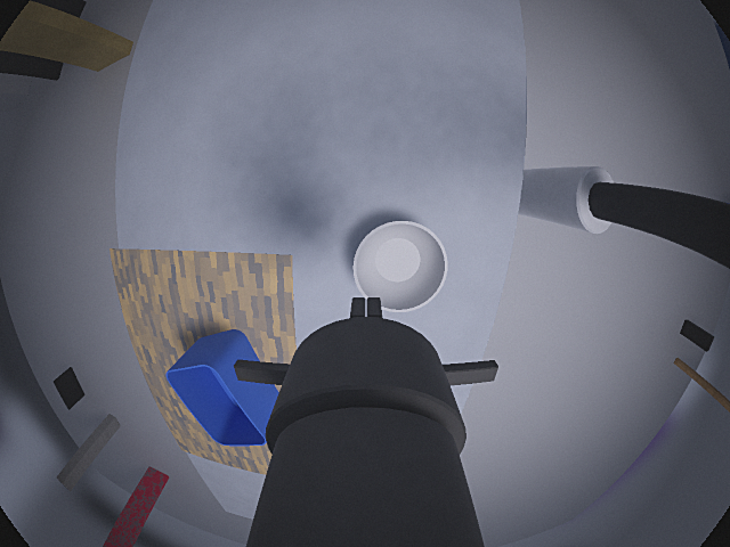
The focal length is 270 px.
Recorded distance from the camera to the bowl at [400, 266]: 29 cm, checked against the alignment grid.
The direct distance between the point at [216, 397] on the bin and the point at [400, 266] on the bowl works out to 32.6 cm.
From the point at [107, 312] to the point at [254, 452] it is 143.4 cm.
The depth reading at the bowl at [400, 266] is 29 cm.
